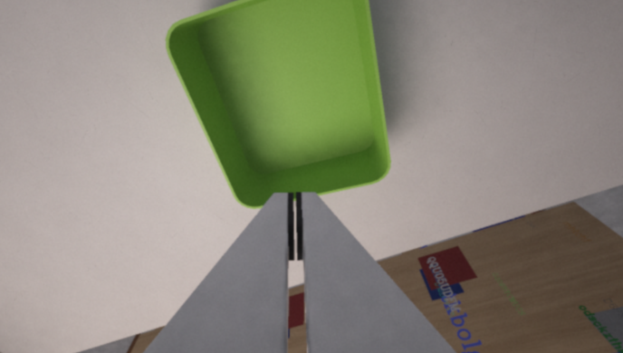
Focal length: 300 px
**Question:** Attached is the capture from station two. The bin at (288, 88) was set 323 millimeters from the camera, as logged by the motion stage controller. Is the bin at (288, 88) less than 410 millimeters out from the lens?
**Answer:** Yep

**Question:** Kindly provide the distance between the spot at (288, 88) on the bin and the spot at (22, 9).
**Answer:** 272 millimeters

